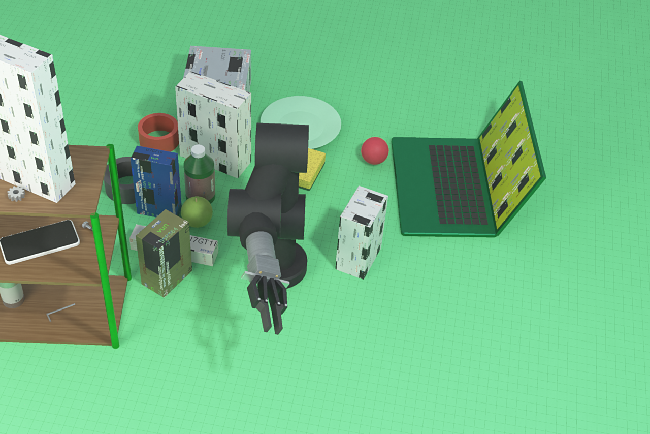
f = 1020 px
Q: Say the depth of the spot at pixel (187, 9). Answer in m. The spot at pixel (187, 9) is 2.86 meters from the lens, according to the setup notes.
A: 2.86
